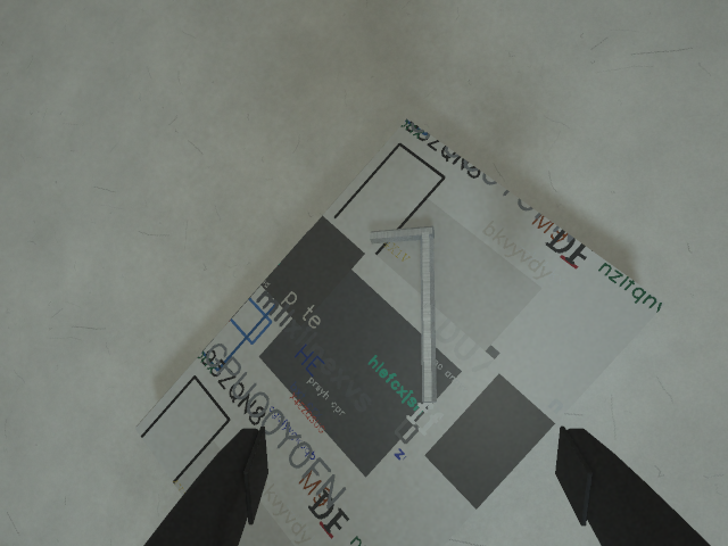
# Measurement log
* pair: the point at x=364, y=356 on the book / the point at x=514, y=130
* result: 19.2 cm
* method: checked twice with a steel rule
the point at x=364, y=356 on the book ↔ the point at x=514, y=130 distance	19.2 cm
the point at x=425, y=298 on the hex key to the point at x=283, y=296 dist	10.2 cm
